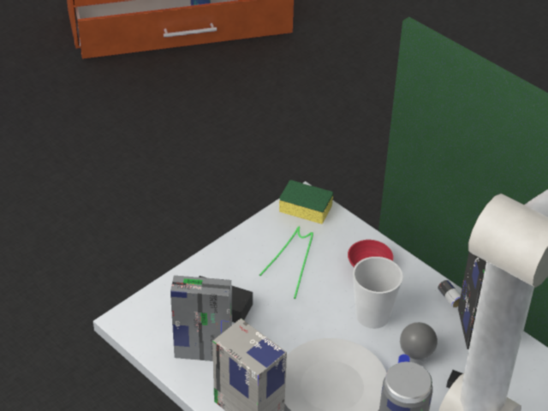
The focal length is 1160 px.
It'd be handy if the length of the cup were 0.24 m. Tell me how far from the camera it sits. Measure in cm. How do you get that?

Real span: about 13.0 cm
Edges: (377, 257), (377, 328)
Span in the image = 328 - 257 = 71 px
Depth = focal length * real span / span in the image = 1160 * 13.0 / 71 = 212.4 cm
